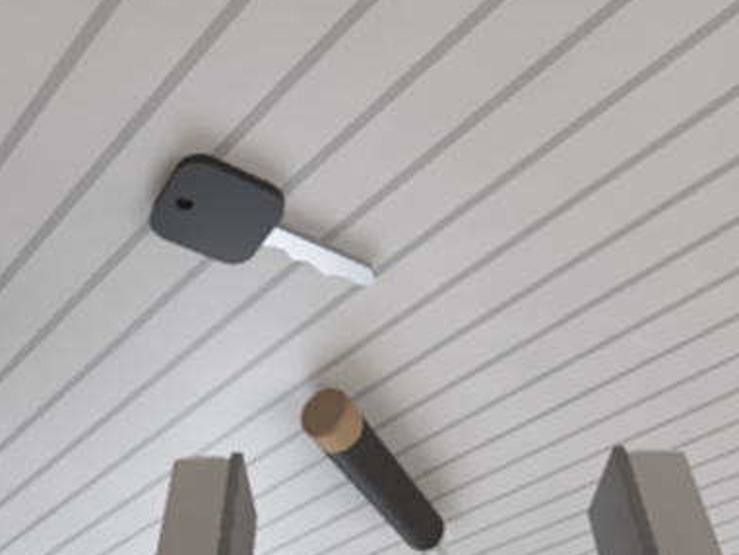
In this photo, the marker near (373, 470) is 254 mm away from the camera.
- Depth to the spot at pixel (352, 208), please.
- 187 mm
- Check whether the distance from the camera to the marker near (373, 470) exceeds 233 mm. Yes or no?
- yes
